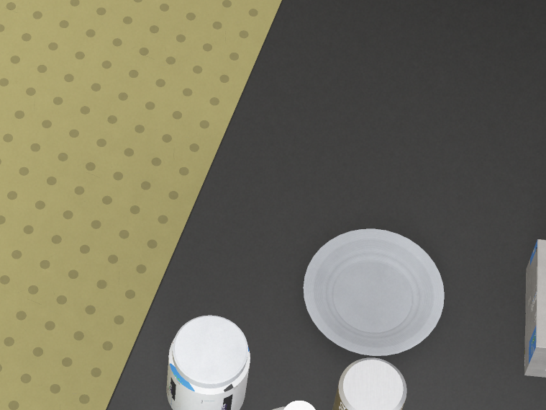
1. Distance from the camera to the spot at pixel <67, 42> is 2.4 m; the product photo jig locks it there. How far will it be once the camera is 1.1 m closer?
1.3 m
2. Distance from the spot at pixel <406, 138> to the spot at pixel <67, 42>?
approx. 0.69 m
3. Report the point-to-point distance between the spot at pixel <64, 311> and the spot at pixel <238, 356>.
approx. 0.66 m
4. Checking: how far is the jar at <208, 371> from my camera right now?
approx. 1.6 m
